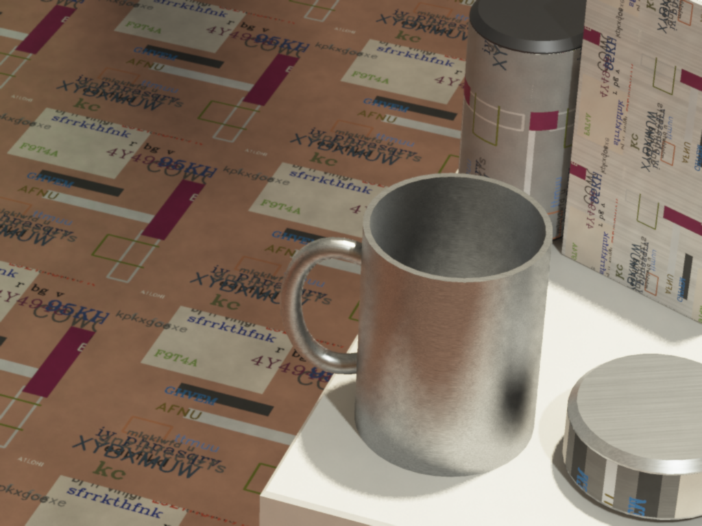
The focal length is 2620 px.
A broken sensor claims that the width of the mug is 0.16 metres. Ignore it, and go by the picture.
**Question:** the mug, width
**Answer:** 0.121 metres

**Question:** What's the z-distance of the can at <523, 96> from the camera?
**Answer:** 1.285 metres

